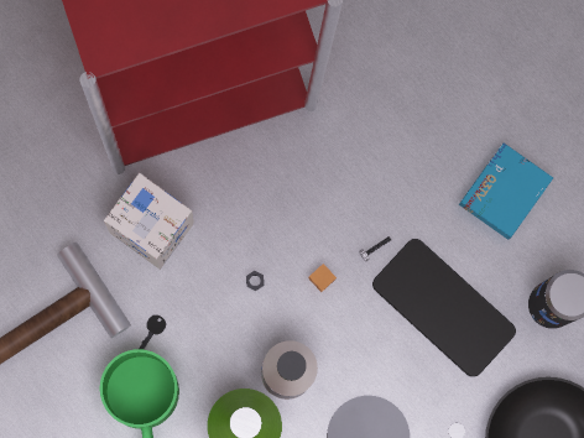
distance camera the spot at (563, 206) I'd estimate 2.34 metres.
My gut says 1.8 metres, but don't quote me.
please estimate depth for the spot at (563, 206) Estimated at 2.34 metres.
